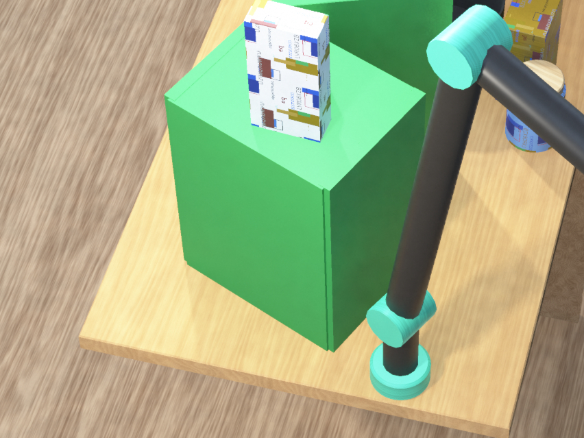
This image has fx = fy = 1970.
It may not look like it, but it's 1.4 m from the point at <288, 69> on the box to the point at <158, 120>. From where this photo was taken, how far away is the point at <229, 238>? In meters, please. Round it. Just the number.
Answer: 2.1
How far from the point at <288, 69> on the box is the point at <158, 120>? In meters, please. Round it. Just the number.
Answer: 1.4
